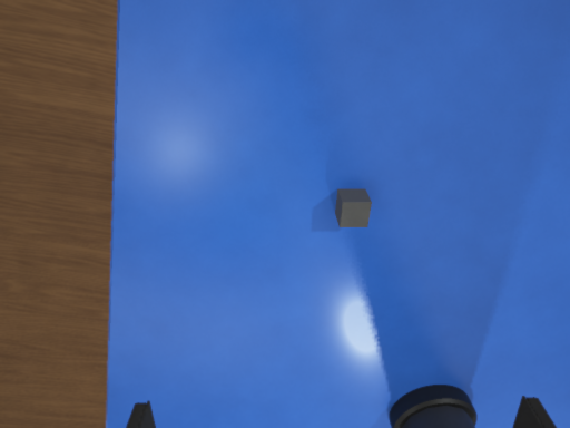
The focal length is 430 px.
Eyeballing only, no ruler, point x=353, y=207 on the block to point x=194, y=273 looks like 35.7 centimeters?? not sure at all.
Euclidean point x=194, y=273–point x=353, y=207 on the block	14.4 centimeters.
